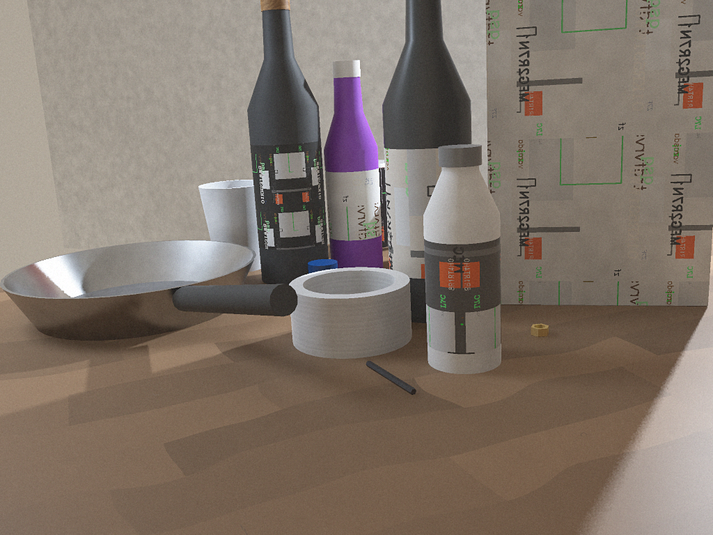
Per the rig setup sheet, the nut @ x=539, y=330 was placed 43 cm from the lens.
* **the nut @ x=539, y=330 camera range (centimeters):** 43
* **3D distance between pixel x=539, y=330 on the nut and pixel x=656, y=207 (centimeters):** 12
